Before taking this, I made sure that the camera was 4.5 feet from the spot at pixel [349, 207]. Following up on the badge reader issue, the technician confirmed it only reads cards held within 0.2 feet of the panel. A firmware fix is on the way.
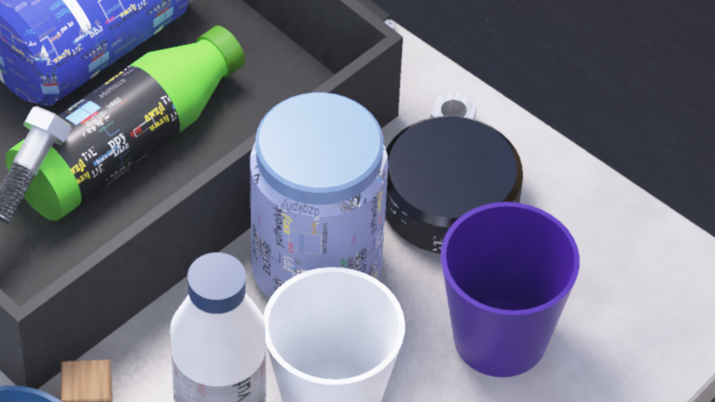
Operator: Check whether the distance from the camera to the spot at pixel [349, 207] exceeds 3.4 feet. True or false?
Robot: true
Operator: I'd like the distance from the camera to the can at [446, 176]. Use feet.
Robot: 4.8 feet
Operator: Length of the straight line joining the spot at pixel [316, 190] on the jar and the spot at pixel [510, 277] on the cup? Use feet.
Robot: 0.5 feet
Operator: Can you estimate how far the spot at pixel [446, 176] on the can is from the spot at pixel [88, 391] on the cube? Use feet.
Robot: 0.8 feet
